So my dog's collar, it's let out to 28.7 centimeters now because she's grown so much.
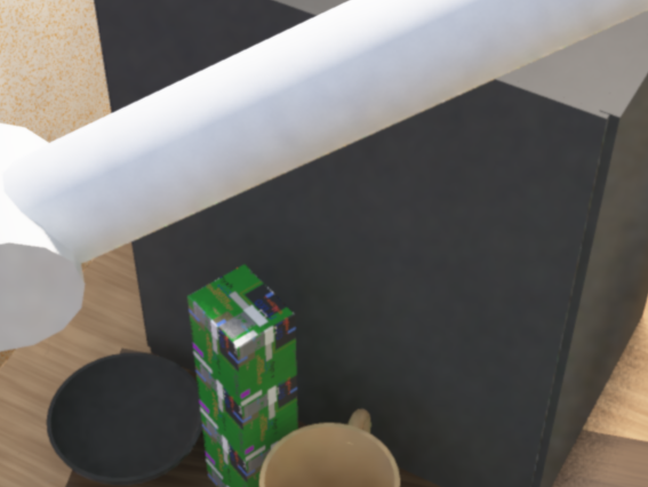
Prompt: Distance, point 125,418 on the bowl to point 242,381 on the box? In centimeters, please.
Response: 20.5

